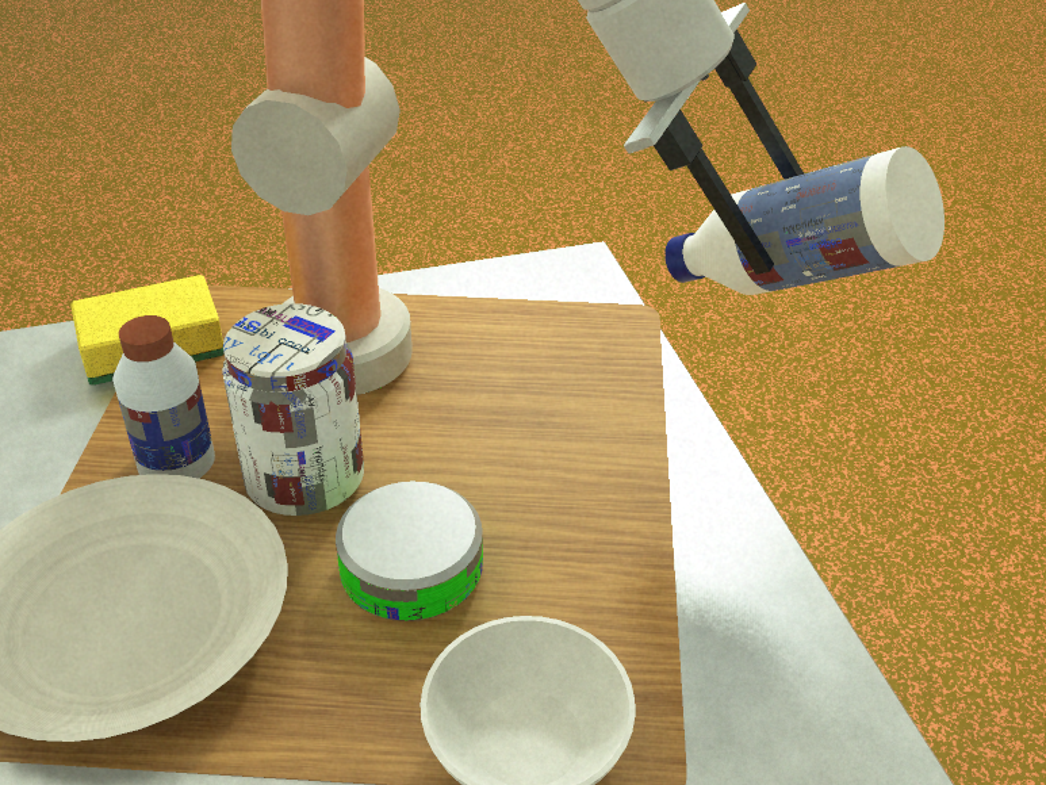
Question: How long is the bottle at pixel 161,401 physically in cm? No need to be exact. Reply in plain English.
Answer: The true length of the bottle at pixel 161,401, not its pixel size, is 11 cm.

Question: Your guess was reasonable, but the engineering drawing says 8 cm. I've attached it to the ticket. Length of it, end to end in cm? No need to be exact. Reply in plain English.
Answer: The true length of the bottle at pixel 161,401, not its pixel size, is 8 cm.

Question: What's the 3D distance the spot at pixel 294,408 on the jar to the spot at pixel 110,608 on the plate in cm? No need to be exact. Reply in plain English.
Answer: A string stretched from the spot at pixel 294,408 on the jar to the spot at pixel 110,608 on the plate would measure 12 cm.

